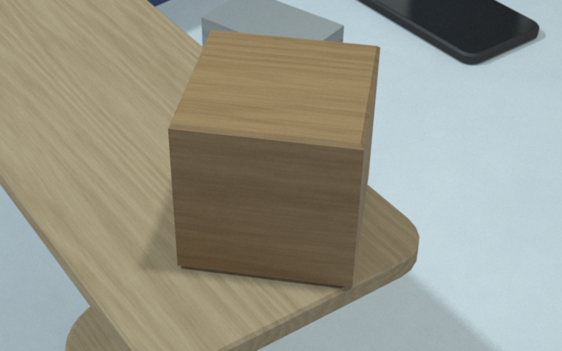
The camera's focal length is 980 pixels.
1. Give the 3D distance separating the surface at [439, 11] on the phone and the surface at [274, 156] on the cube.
~42.8 centimetres.
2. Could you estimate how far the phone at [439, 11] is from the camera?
~65.7 centimetres.
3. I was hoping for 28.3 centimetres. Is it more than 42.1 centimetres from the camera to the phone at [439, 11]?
Yes.
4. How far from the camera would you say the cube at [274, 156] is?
~25.6 centimetres.
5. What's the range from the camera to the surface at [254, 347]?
~27.1 centimetres.
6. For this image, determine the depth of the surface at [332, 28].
~59.4 centimetres.
